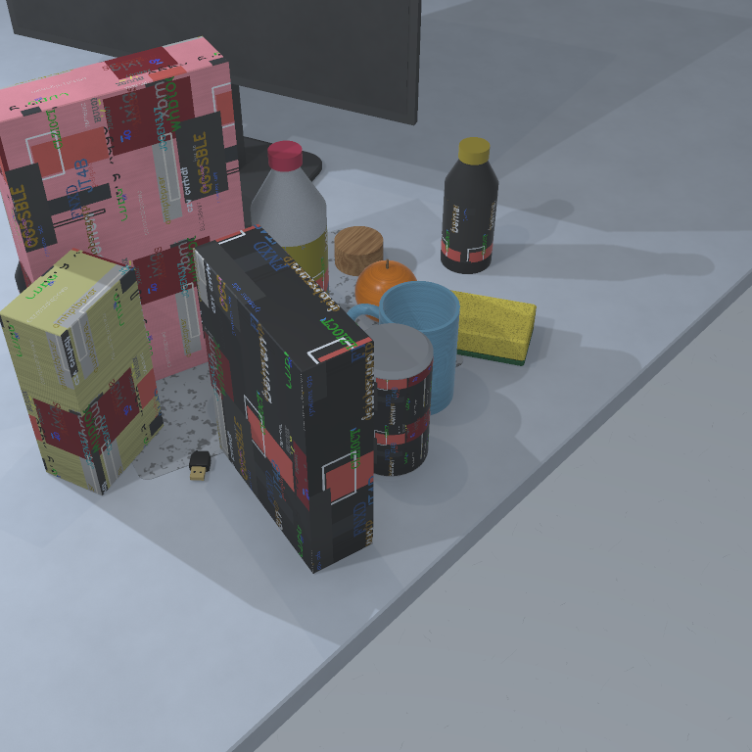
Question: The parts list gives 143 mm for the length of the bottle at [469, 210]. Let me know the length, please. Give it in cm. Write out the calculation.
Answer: Physical size ≈ 14.3 cm (as stated)
No estimate is needed, so the answer is 14.3 cm.
